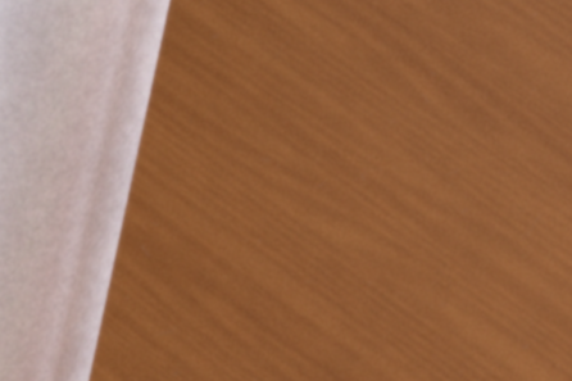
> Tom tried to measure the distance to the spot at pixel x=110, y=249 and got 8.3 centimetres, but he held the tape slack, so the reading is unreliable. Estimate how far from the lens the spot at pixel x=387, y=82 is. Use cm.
About 262.6 centimetres.
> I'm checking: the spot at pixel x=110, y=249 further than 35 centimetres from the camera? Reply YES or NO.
YES.
